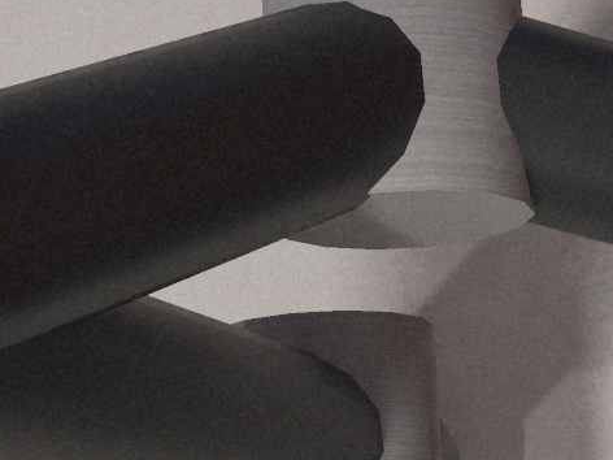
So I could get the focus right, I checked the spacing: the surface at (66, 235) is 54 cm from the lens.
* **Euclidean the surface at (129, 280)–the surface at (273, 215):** 5.9 cm.
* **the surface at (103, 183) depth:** 55.2 cm.
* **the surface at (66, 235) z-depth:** 54 cm.
